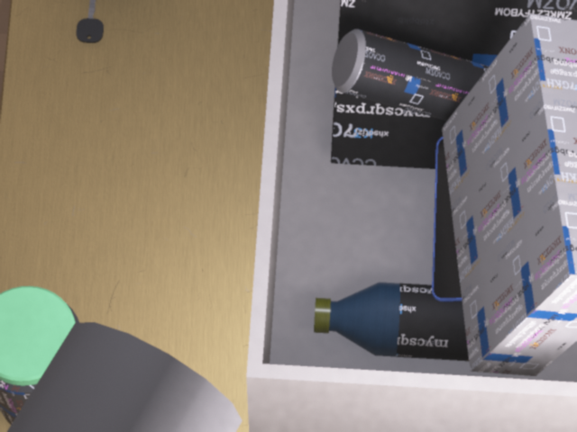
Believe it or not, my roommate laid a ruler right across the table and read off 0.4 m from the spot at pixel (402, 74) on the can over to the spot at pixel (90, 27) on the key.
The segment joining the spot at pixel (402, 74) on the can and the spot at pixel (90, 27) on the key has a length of 0.4 m.
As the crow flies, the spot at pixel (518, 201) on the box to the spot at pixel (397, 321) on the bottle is 0.2 m.
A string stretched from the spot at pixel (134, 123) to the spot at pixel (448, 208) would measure 0.3 m.
